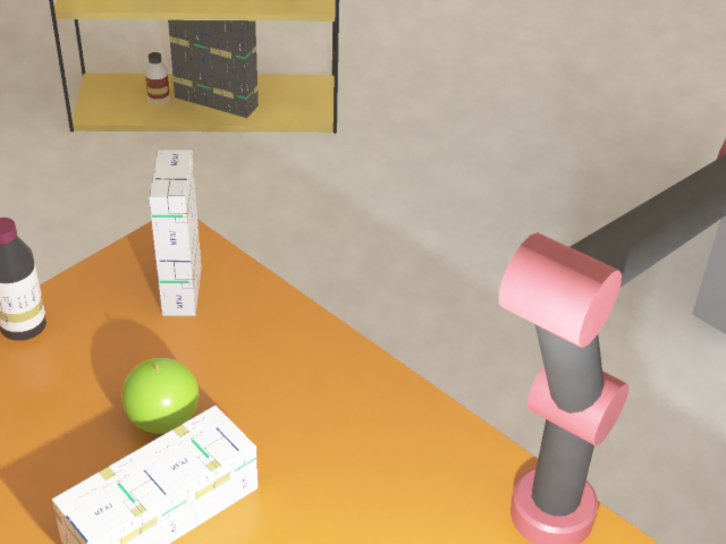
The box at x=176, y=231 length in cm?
approximately 20 cm

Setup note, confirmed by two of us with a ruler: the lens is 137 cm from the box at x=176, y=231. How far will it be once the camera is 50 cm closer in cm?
87 cm

